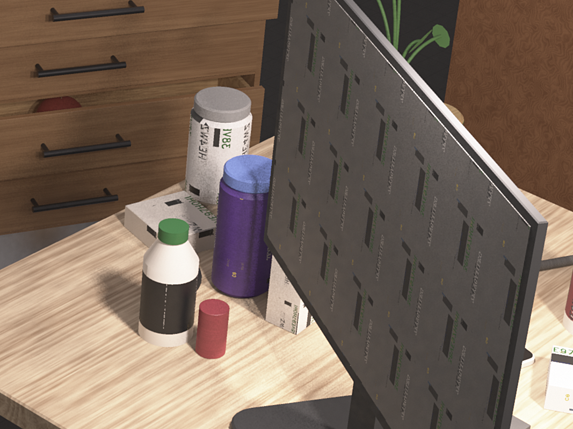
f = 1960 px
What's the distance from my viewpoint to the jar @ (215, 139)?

The camera is separated from the jar @ (215, 139) by 7.1 ft.

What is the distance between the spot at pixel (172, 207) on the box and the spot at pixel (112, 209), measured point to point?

Measured in 3D, the distance from the spot at pixel (172, 207) on the box to the spot at pixel (112, 209) is 4 ft.

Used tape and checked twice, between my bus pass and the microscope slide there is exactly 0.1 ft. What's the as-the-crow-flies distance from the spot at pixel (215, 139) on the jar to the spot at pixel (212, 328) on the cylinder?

Measured in 3D, the distance from the spot at pixel (215, 139) on the jar to the spot at pixel (212, 328) on the cylinder is 1 ft.

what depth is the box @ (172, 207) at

Seen from the camera, the box @ (172, 207) lies at a depth of 7 ft.

